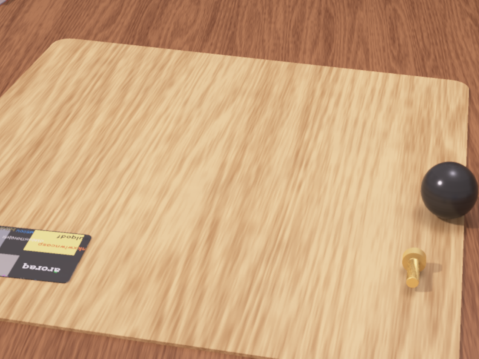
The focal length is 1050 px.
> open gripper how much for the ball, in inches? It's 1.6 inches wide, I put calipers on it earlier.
For the ball, the width is 1.6 inches.
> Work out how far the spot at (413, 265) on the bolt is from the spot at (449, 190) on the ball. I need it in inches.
The Euclidean distance from the spot at (413, 265) on the bolt to the spot at (449, 190) on the ball measures 2.9 inches.
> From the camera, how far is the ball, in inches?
Measured from the camera, the ball is 29.2 inches away.
